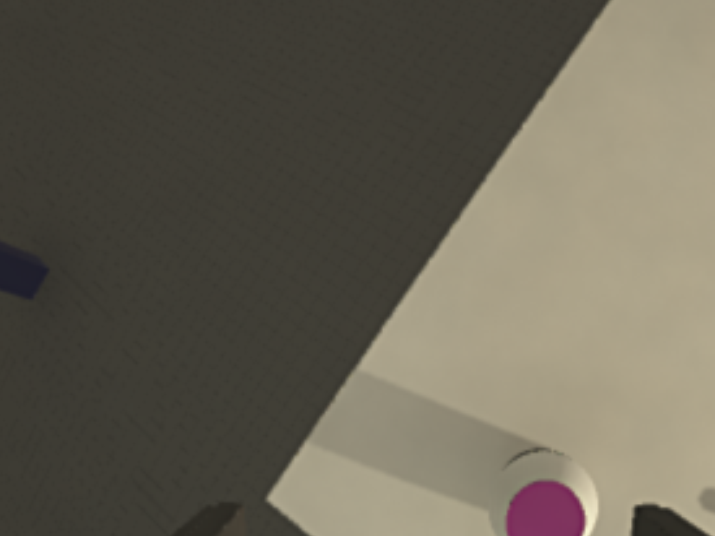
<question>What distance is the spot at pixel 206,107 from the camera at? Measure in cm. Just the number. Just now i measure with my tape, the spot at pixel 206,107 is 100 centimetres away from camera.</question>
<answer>100</answer>
